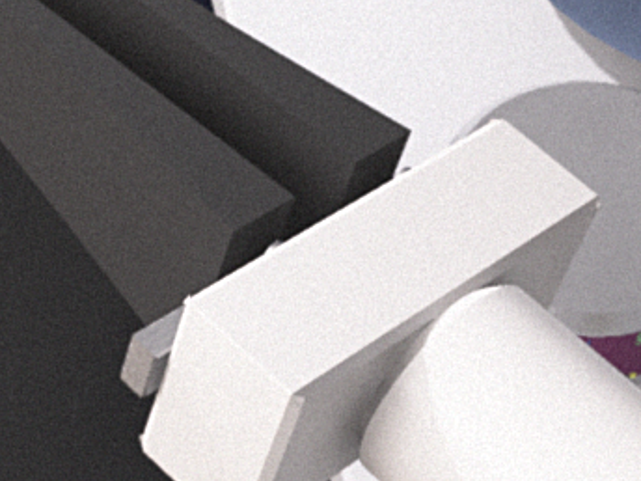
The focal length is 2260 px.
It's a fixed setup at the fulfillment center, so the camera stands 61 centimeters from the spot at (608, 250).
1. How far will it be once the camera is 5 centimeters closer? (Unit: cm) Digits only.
56
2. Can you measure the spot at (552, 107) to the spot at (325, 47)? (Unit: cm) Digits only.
8.7
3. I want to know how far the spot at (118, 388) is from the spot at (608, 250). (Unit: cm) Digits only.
84.8
